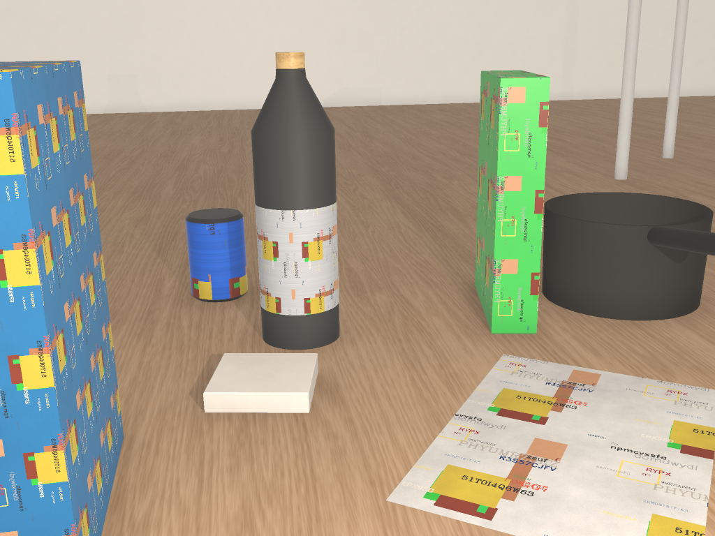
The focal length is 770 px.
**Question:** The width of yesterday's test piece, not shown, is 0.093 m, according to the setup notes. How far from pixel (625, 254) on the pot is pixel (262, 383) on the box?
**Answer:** 0.45 m

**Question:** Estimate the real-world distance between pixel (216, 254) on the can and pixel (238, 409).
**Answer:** 0.32 m

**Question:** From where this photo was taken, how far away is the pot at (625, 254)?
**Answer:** 0.88 m

